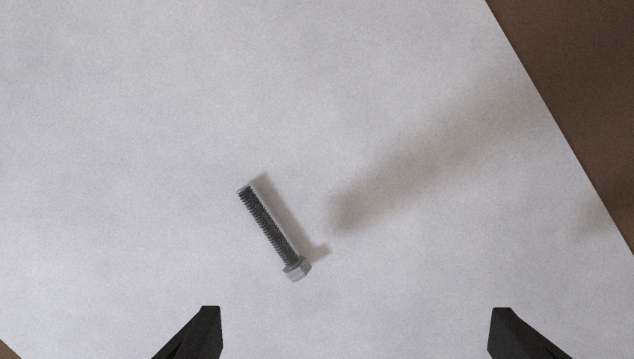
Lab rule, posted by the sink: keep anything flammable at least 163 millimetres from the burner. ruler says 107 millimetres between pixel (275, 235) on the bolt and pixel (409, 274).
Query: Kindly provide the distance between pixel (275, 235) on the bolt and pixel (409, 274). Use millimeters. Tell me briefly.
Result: No need to estimate: it's 107 millimetres.
